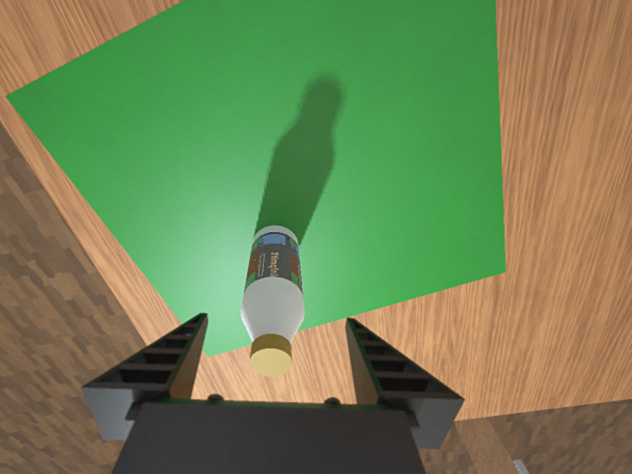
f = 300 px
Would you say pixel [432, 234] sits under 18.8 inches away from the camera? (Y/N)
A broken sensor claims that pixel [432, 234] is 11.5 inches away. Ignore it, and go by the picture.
Y
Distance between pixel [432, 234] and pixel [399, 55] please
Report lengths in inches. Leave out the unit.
7.4
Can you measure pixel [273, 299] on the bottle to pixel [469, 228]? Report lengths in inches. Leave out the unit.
9.8
